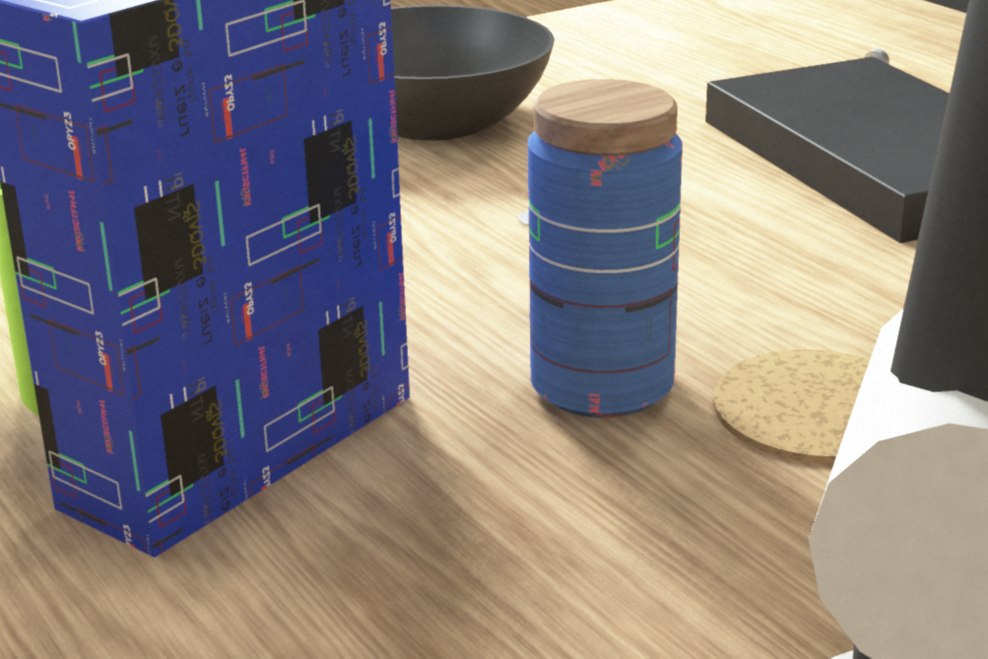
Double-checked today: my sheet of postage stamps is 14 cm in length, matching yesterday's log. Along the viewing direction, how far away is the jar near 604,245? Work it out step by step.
Actual size ≈ 15.6 cm
Edge pixels: (605, 79), (605, 417)
Size in the image = 417 - 79 = 338 px
Focal length ≈ 1570 px
Distance = focal length × actual size / size in the image = 1570 × 15.6 / 338 = 72.5 cm
